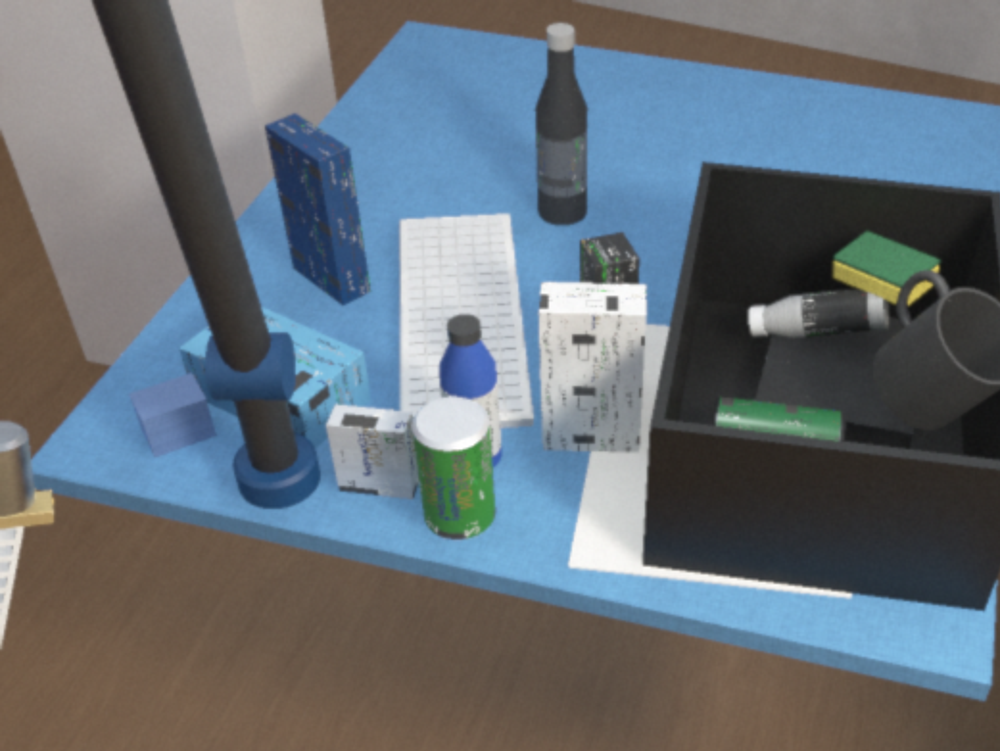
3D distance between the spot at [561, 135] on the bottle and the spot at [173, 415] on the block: 53 cm.
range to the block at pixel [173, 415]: 116 cm.
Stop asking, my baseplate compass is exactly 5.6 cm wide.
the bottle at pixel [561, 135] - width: 6 cm.
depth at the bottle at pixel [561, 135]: 138 cm.
